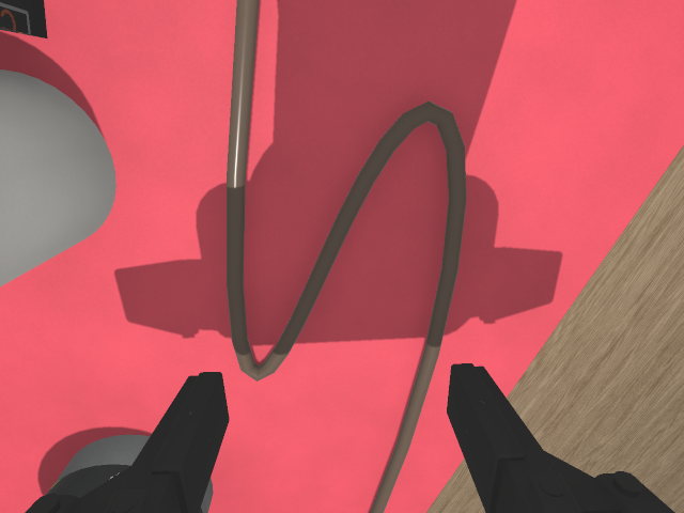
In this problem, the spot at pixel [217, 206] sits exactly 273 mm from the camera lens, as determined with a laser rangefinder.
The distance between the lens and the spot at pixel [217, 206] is 273 mm.
